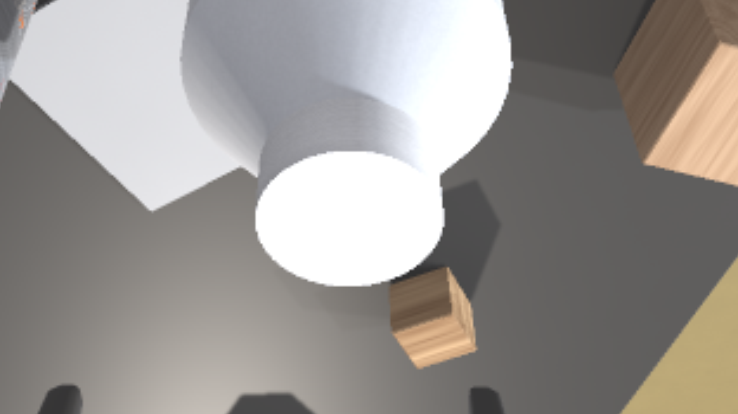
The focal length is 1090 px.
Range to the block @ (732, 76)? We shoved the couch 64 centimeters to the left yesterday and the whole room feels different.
26.6 centimeters

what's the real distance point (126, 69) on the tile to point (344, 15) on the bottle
14.4 centimeters

